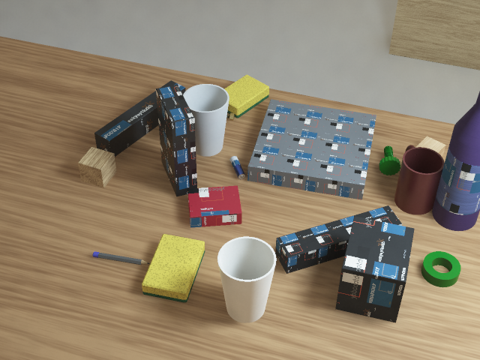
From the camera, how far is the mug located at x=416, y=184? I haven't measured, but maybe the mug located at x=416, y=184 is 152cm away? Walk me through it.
True span ≈ 11.6 cm
Edges: (410, 213), (426, 147)
Apparent span = √((426 − 410)² + (213 − 147)²) = 68 px
Focal length ≈ 770 px
Distance = focal length × true span ÷ apparent span = 770 × 11.6 ÷ 68 = 131.4 cm
